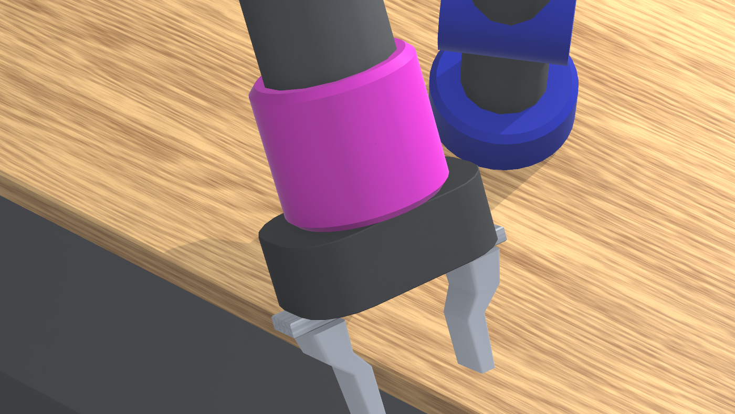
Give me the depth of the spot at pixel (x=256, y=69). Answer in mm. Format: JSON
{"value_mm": 1310}

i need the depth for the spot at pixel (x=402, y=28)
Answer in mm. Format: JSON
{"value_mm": 1325}

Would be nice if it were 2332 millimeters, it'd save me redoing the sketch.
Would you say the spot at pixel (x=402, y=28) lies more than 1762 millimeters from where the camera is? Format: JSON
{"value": false}

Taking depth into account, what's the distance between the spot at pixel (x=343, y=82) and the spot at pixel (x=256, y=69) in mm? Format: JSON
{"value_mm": 546}

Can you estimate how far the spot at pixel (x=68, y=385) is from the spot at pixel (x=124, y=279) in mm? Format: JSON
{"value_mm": 134}

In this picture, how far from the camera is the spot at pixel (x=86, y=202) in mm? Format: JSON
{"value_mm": 1262}

